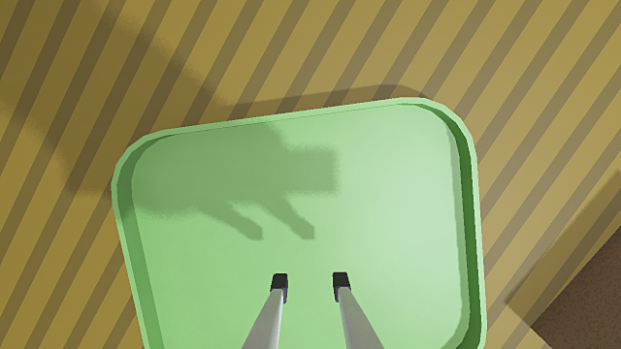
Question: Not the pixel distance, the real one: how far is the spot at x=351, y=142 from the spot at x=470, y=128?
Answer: 6.5 cm.

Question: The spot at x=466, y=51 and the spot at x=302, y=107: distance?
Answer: 9.2 cm.

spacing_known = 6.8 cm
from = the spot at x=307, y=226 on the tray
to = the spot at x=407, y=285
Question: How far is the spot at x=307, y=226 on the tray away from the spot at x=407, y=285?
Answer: 6.8 cm.

